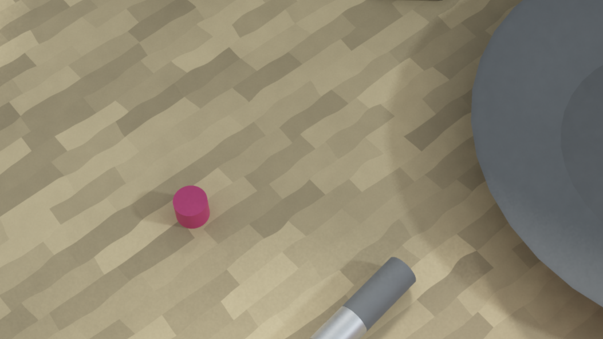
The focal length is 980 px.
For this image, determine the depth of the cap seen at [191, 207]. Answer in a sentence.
The cap seen at [191, 207] sits about 418 mm away.
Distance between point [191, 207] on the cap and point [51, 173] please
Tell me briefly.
Around 72 mm.
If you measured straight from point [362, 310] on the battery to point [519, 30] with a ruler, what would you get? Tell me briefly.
About 156 mm.
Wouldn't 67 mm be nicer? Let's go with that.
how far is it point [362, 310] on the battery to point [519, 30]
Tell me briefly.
Around 156 mm, point to point.
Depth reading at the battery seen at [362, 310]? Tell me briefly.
About 393 mm.
